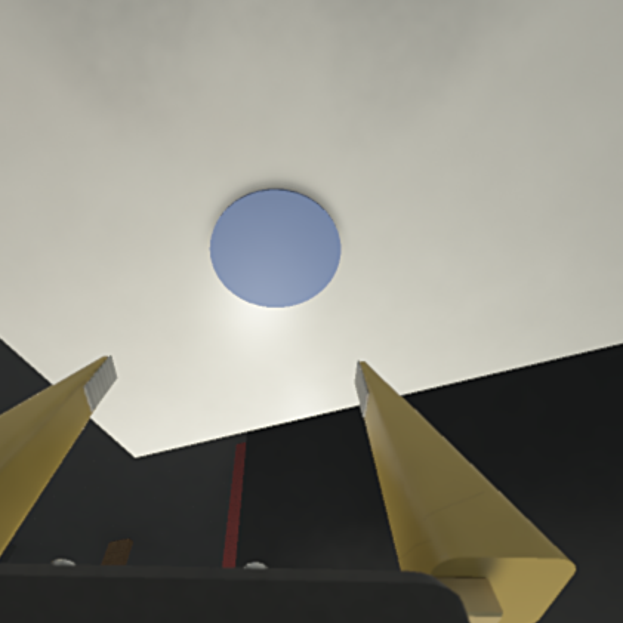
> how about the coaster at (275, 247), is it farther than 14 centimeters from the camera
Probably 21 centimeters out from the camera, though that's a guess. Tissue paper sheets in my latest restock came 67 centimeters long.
yes
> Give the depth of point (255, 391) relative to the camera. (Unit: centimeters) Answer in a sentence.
Seen from the camera, point (255, 391) lies at a depth of 31.5 centimeters.
